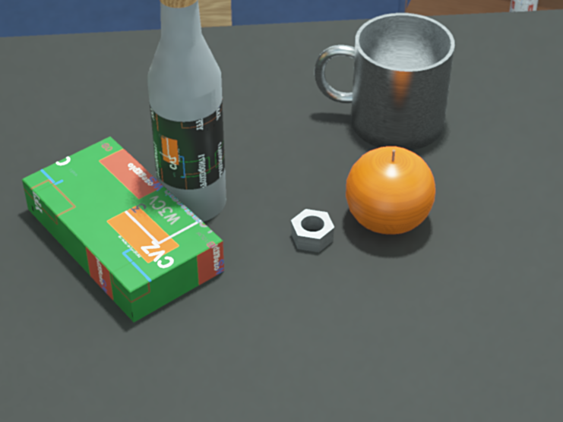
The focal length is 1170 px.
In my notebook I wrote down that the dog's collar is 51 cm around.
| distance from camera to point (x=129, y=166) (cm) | 102 |
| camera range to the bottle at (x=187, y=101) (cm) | 92.9 |
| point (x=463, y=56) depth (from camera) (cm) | 119.8 |
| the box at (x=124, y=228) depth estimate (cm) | 96.5 |
